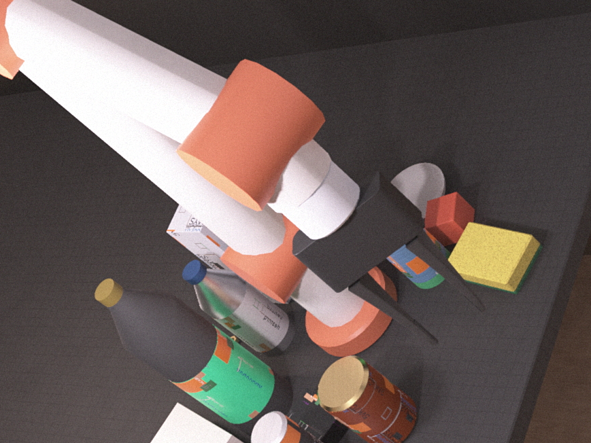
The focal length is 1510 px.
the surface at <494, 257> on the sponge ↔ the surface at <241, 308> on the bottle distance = 0.35 m
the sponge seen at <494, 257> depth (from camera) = 1.85 m
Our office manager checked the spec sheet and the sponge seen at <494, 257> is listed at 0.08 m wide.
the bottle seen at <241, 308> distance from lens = 2.03 m
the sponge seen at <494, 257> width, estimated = 0.08 m
